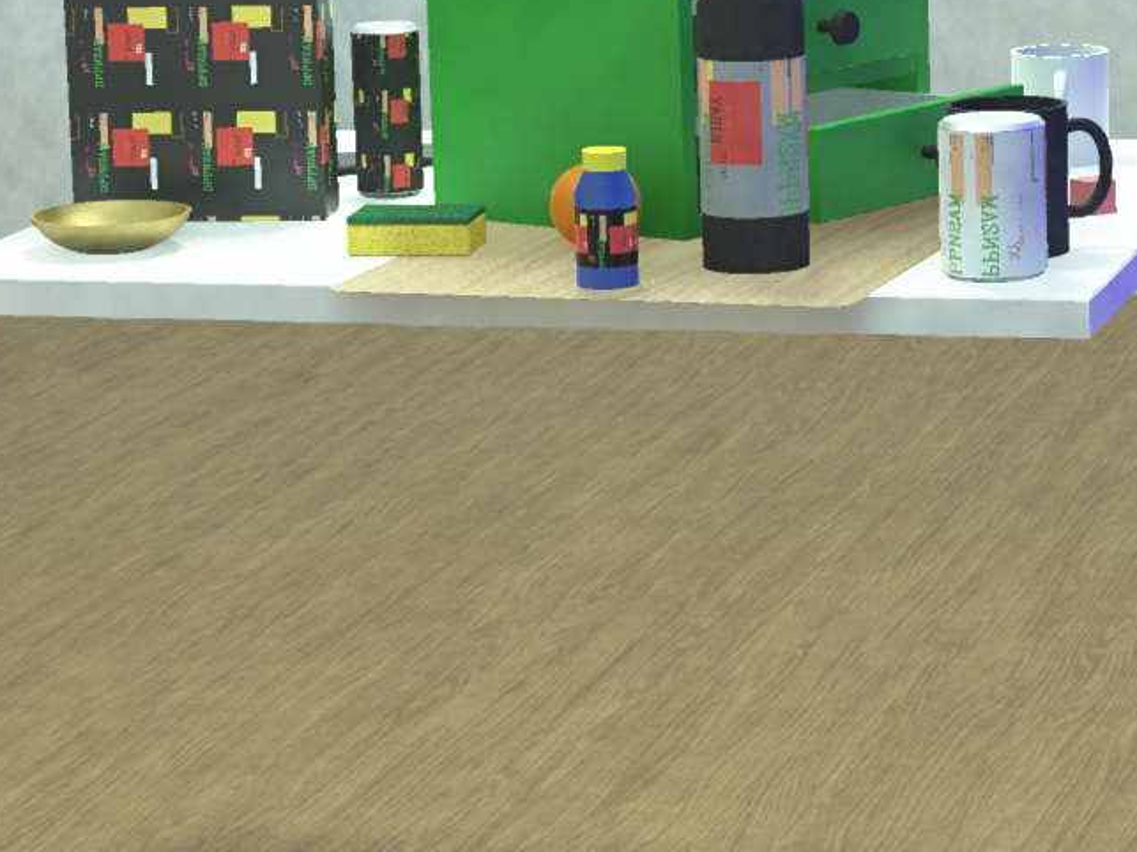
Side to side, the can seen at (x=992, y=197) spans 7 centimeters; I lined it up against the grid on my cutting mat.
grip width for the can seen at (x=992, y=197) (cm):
7
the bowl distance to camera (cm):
332
